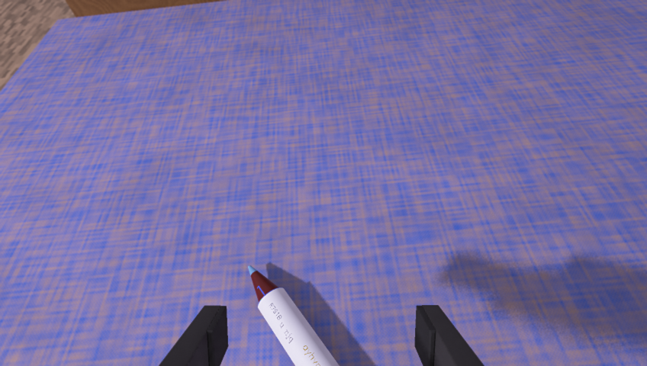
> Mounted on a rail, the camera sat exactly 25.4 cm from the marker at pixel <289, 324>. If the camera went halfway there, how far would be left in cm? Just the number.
12.7
